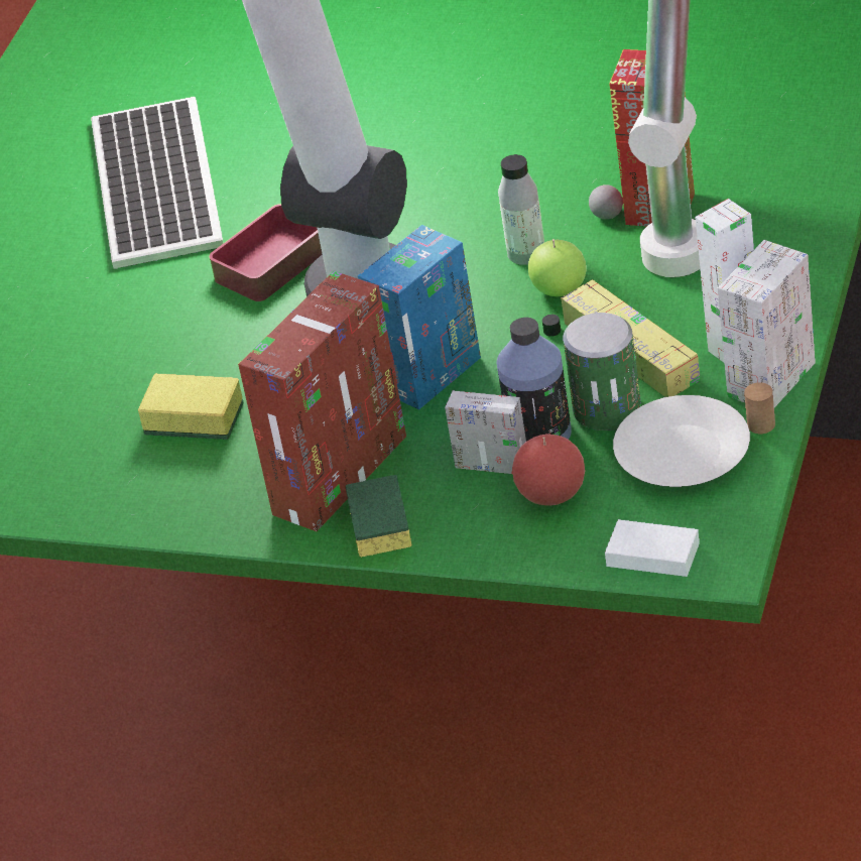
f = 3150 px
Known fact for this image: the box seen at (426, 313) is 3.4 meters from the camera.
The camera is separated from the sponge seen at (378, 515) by 3.3 meters.
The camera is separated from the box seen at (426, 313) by 3.4 meters.
